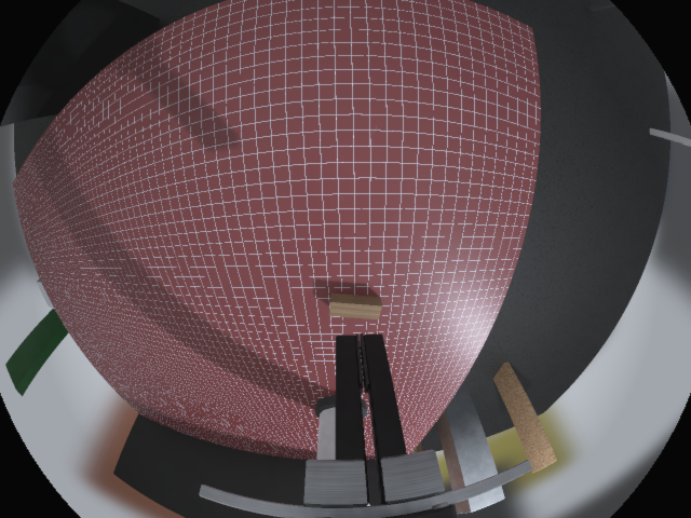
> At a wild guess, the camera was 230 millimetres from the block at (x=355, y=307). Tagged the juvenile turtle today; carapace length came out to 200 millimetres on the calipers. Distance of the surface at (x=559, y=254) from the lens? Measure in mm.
About 1122 millimetres
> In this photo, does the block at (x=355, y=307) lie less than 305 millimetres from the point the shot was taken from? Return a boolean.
True
